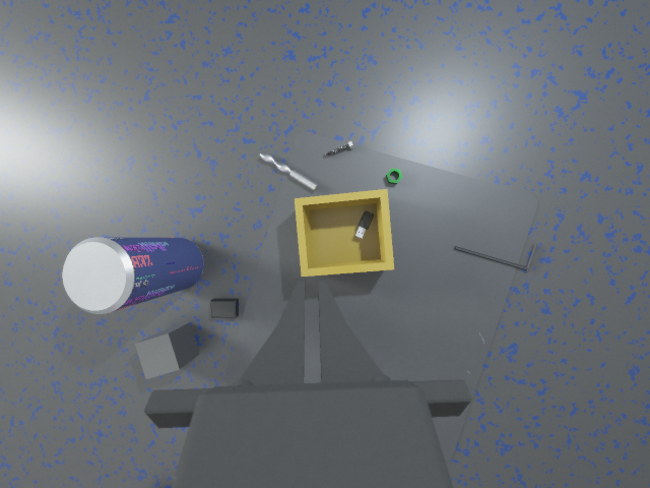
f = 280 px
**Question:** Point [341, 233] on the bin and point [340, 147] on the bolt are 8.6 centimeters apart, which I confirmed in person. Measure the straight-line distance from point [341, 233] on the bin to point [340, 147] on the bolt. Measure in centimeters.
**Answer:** 8.6 centimeters

